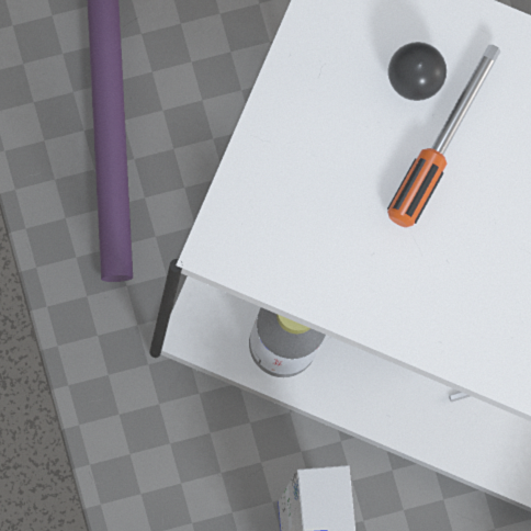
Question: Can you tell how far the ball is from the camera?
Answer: Approx. 2.16 metres.

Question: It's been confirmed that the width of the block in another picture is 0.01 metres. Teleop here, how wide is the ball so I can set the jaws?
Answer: Approx. 0.04 metres.

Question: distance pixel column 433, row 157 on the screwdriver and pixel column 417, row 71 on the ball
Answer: Approx. 0.06 metres.

